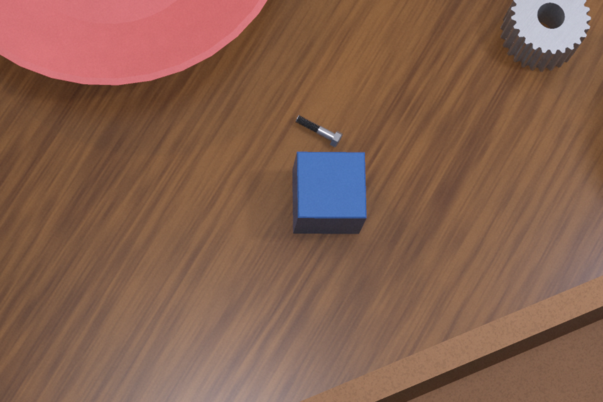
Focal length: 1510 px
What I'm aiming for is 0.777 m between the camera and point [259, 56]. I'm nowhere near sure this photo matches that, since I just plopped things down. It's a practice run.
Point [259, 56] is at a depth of 0.663 m.
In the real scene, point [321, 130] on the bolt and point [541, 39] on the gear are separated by 0.103 m, point to point.
